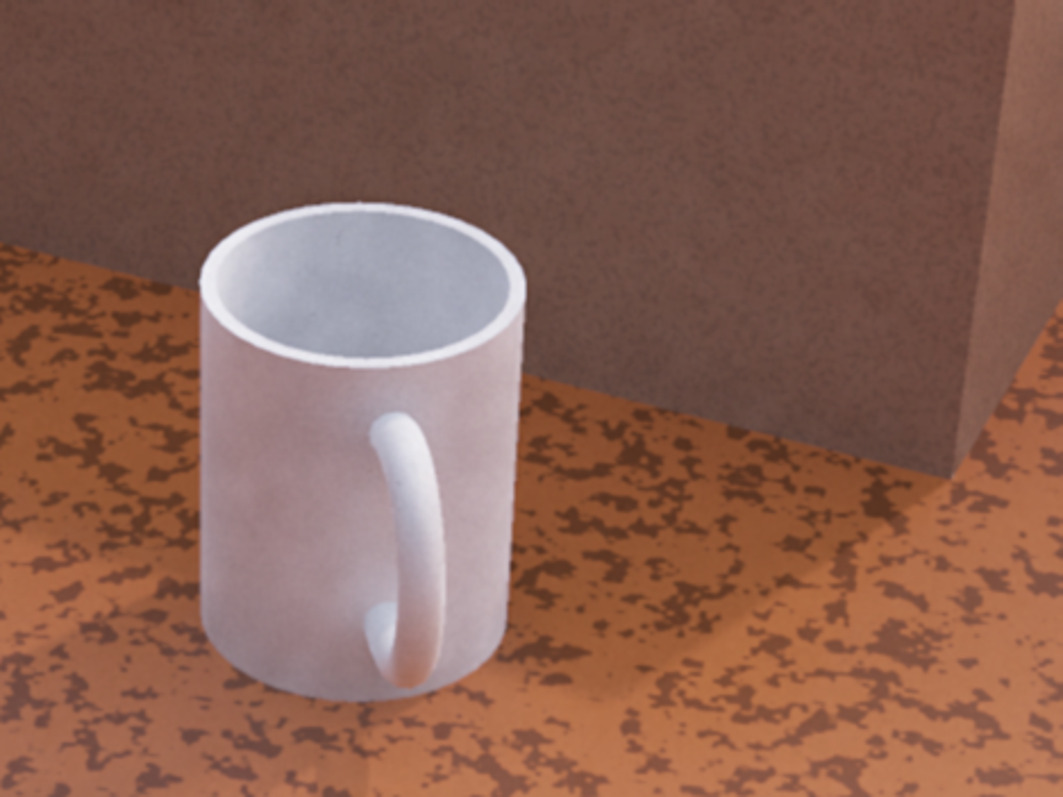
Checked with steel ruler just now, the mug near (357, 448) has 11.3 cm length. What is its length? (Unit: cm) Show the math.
Actual size ≈ 11.3 cm (given)
There's nothing to calculate: the length is 11.3 cm.
